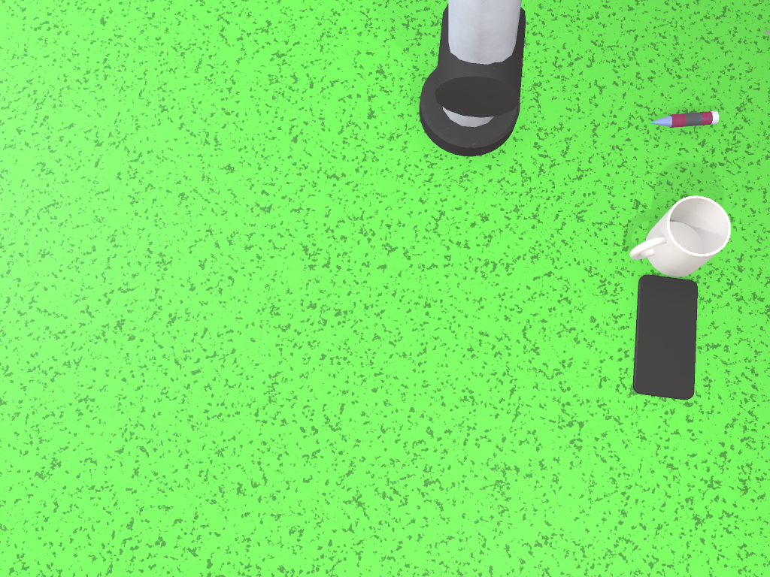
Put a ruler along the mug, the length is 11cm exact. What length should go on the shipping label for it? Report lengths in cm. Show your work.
Physical size = 11.0 cm (given)
There's nothing to calculate: the length is 11.0 cm.
